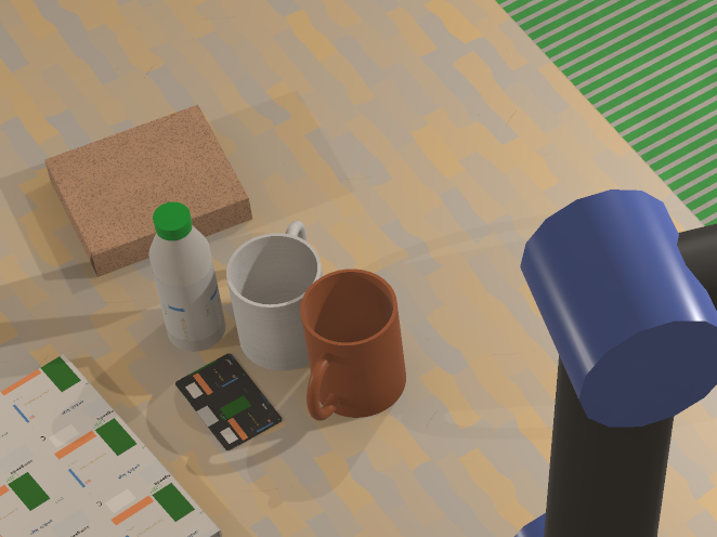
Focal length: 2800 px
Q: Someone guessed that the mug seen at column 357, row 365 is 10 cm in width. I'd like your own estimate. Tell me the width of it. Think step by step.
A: Distance from the camera: about 225.5 cm
Edges: (307, 346), (401, 340)
Apparent size = sqrt((401 - 307)^2 + (346 - 340)^2) = 94 px
Physical size = distance from the camera * apparent size / focal length = 225.5 * 94 / 2800 = 7.6 cm
